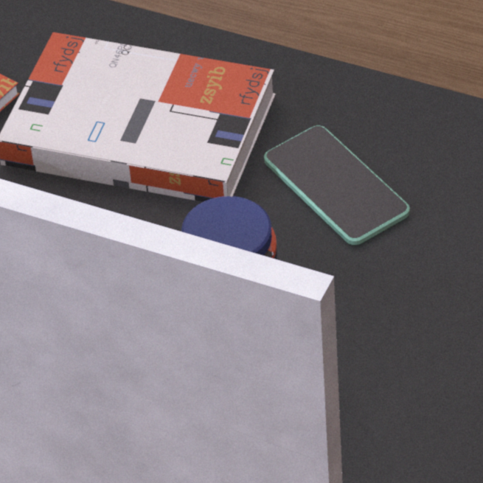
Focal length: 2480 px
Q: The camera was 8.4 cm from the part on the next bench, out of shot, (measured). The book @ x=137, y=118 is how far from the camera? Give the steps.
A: Physical size: about 22.6 cm
Edge pixels: (19, 98), (256, 138)
Size in the image = sqrt((256 - 19)^2 + (138 - 98)^2) = 240 px
Depth = focal length * physical size / size in the image = 2480 * 22.6 / 240 = 233.5 cm
